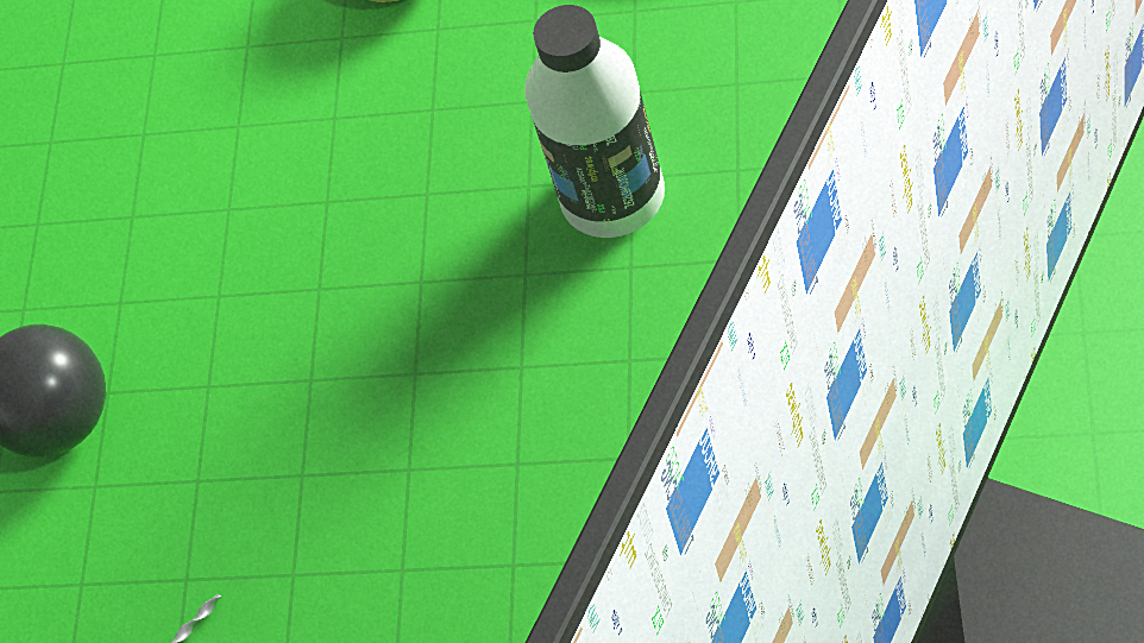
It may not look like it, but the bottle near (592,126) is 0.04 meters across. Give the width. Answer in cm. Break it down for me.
Real size ≈ 4.0 cm, as given
There's nothing to calculate: the width is 4.0 cm.
